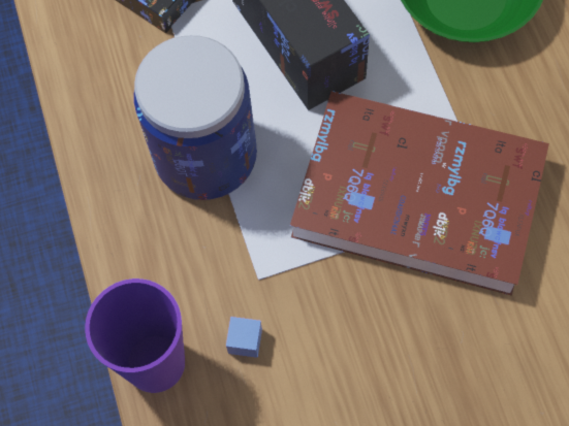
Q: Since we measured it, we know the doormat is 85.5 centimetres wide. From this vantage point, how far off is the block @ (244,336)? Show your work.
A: Physical size: about 2.4 cm
Edge pixels: (228, 334), (259, 339)
Apparent size = sqrt((259 - 228)^2 + (339 - 334)^2) = 31 px
Focal length: about 1100 px
Distance = focal length * physical size / apparent size = 1100 * 2.4 / 31 = 85.2 cm
